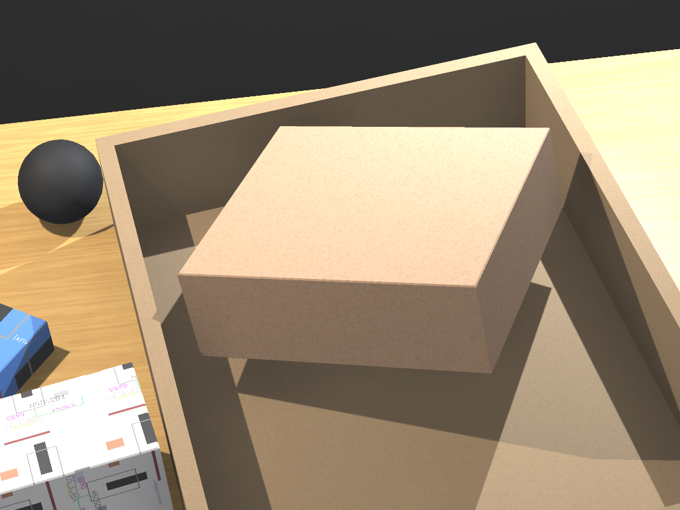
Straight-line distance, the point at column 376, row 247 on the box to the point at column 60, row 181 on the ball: 259 mm.
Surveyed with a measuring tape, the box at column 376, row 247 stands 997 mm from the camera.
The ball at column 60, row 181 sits 1150 mm from the camera.
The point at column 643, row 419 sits 1025 mm from the camera.
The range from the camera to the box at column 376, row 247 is 997 mm.
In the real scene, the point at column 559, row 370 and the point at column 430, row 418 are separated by 86 mm, point to point.
